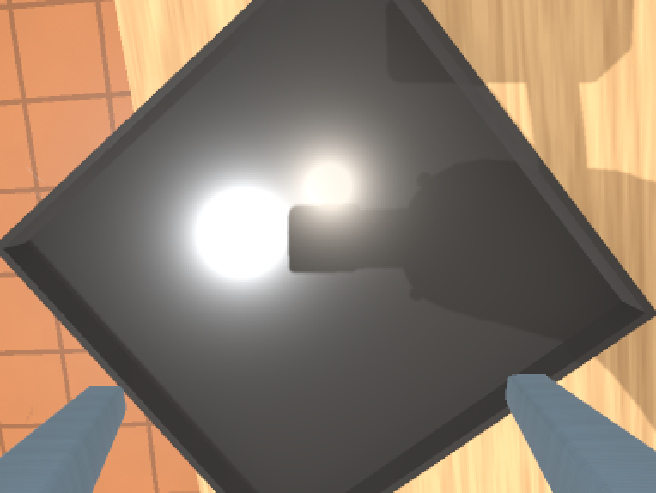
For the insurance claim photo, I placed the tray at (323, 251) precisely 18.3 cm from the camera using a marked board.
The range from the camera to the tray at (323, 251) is 18.3 cm.
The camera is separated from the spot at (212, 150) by 17.8 cm.
